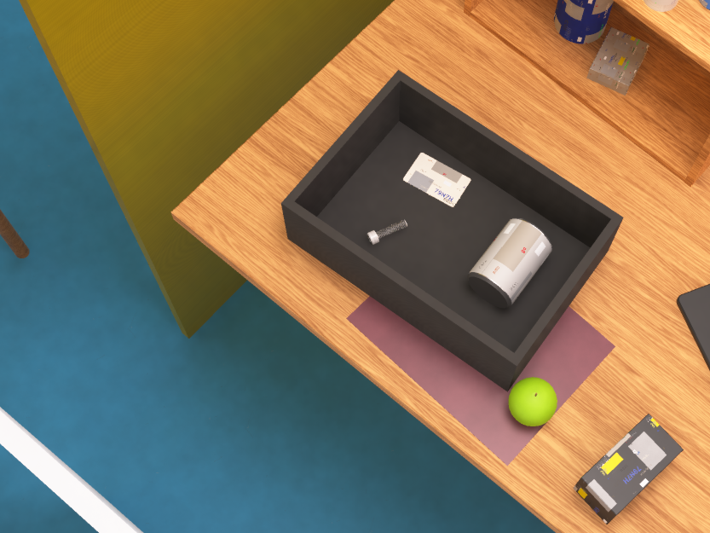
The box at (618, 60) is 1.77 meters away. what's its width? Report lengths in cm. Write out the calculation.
Depth ≈ 177.0 cm (your figure)
Endpoints: (598, 51), (637, 70)
Apparent size = √((637 - 598)² + (70 - 51)²) = 43 px
Focal length ≈ 1160 px
Physical size = depth · apparent size / focal length = 177.0 · 43 / 1160 = 6.6 cm
